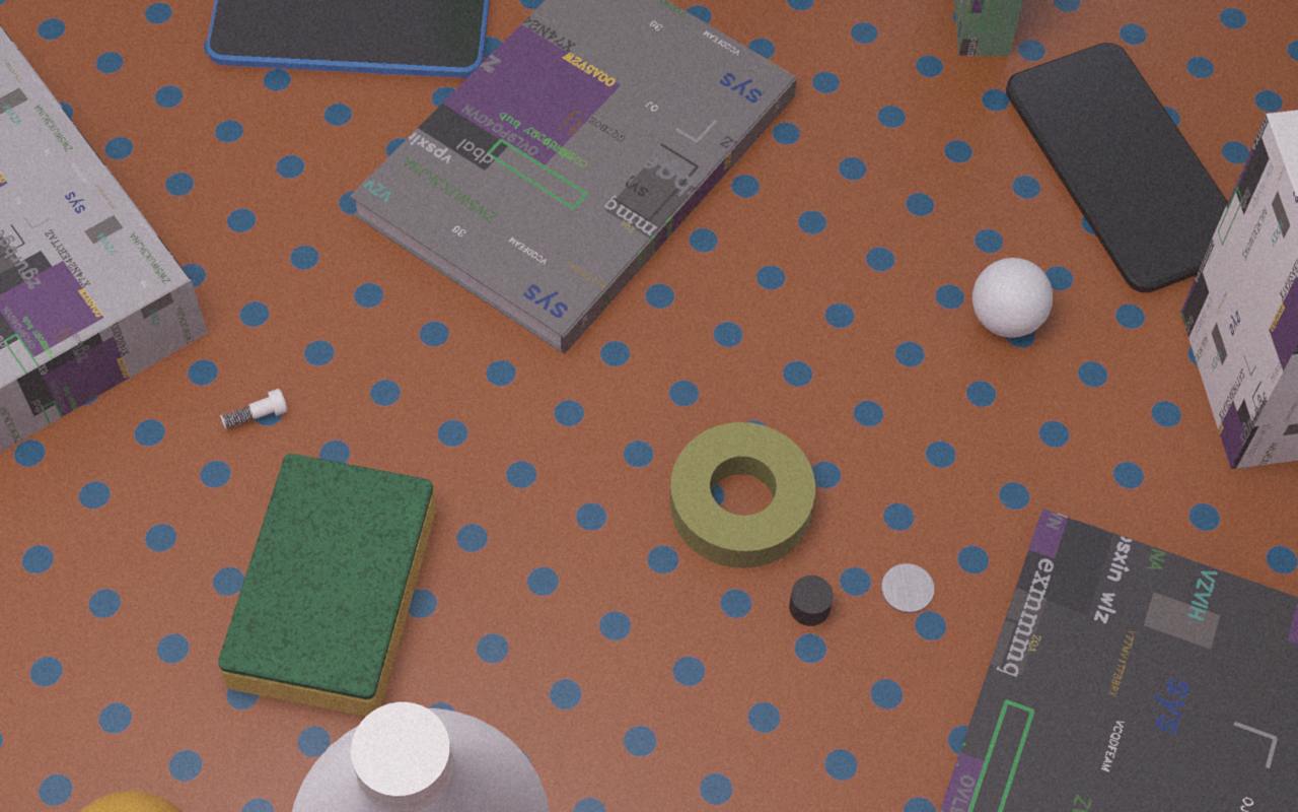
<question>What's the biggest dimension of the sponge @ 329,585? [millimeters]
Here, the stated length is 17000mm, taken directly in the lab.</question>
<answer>I think there's been a mix-up: it looks like 116mm, not 17000mm.</answer>
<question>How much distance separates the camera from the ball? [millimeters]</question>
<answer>1071mm.</answer>
